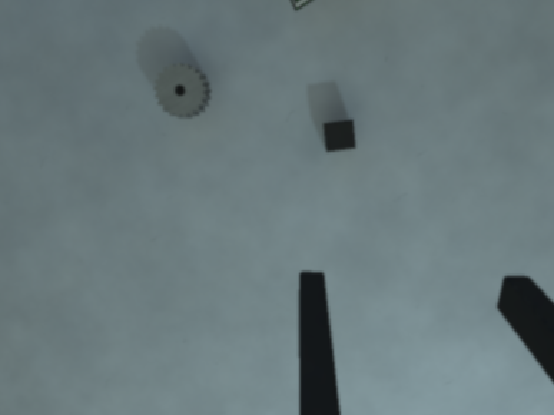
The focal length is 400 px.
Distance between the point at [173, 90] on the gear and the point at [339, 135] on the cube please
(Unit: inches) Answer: roughly 4.9in
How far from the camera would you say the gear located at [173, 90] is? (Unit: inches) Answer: roughly 11.4in
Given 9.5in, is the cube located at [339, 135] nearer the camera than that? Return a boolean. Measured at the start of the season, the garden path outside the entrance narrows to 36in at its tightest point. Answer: false
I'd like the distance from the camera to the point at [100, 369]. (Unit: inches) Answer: roughly 14.2in
